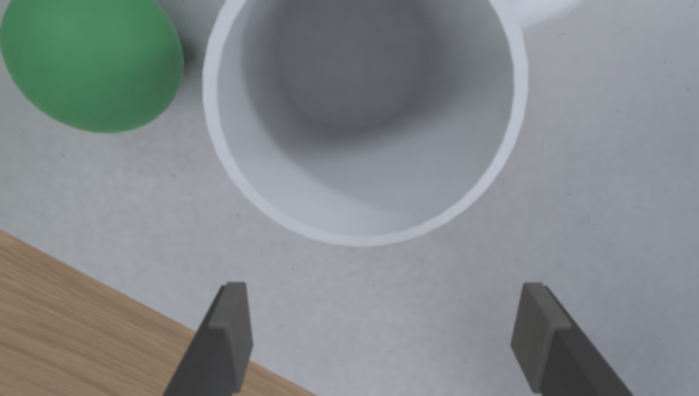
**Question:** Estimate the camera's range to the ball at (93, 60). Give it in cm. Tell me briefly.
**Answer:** About 13 centimetres from the camera.

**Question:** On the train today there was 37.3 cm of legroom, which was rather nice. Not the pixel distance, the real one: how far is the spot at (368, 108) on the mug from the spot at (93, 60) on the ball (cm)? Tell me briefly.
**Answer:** They're about 10.7 centimetres apart.

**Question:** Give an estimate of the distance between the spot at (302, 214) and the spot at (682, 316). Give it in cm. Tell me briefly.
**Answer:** 27.1 centimetres

